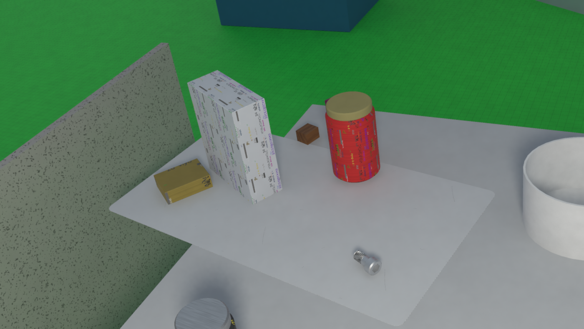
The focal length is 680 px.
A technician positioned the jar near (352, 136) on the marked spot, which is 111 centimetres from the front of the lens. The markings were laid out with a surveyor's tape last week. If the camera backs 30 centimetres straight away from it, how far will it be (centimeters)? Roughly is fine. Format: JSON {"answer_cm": 141}
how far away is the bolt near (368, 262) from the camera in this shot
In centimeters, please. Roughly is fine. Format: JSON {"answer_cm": 97}
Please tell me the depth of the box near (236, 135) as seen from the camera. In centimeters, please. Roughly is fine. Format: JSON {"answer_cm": 108}
